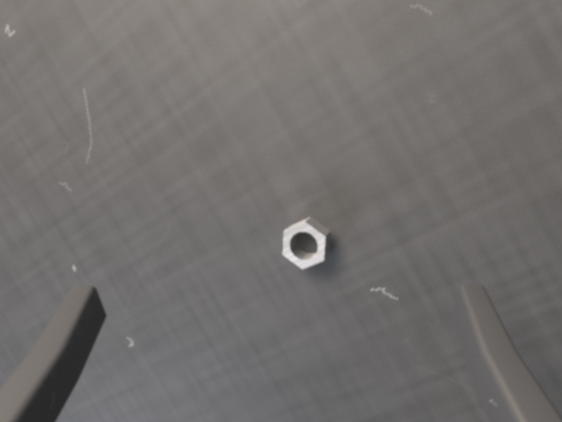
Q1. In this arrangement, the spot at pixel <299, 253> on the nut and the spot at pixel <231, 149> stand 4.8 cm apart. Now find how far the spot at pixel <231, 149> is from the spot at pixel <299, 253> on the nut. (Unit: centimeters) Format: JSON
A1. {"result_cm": 4.8}

